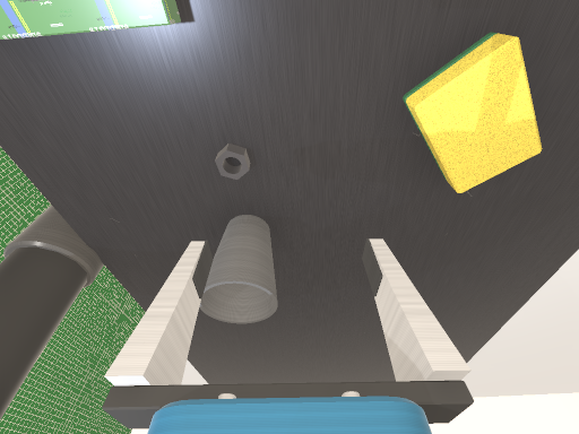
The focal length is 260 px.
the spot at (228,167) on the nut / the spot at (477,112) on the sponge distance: 20 cm
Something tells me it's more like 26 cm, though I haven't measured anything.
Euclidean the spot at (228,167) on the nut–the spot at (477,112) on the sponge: 20 cm
